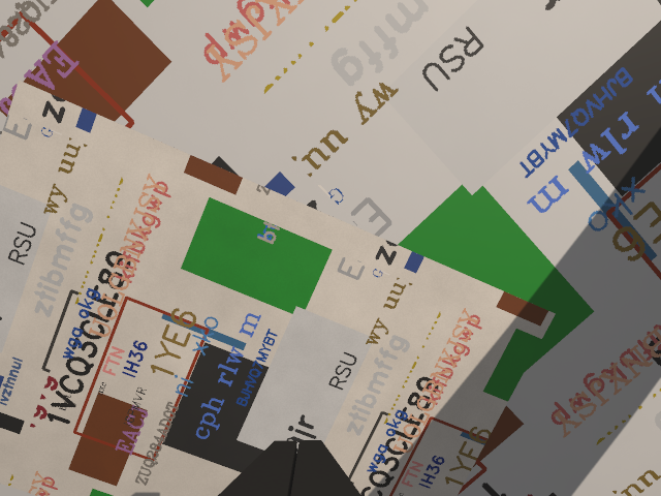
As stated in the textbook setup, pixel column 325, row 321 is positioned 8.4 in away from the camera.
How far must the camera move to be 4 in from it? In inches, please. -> 4.4 in
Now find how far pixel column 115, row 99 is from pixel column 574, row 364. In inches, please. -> about 8.6 in
